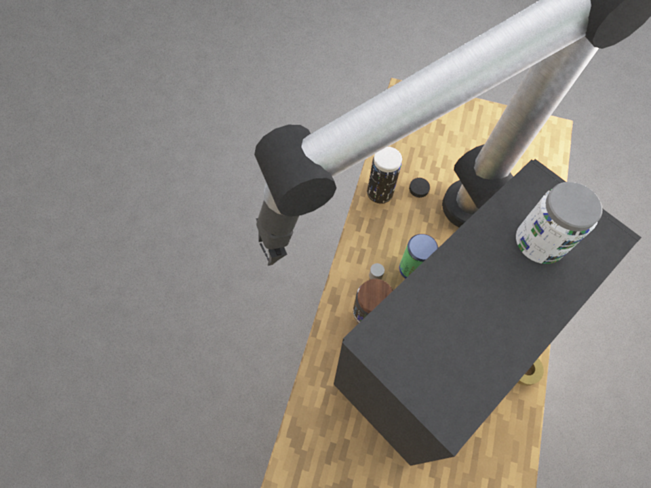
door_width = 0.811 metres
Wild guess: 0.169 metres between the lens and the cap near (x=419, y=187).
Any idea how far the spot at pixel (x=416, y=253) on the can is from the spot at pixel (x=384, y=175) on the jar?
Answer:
0.198 metres
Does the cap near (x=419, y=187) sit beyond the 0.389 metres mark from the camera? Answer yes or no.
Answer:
yes
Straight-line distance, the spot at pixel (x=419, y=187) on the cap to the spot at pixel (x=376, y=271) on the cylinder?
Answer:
0.265 metres
